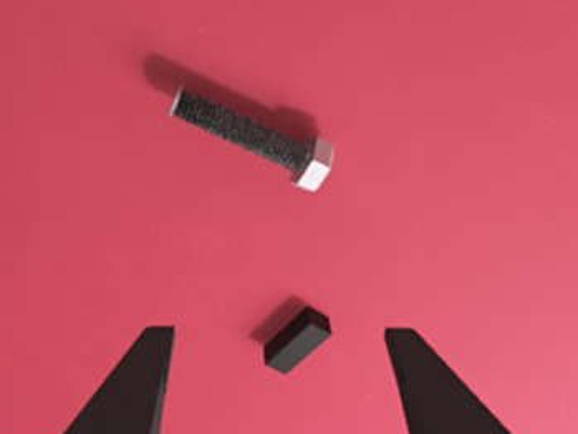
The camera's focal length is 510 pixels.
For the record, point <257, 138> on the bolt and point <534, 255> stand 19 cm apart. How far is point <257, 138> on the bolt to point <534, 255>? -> 19 cm
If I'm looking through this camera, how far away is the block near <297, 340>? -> approximately 32.6 cm
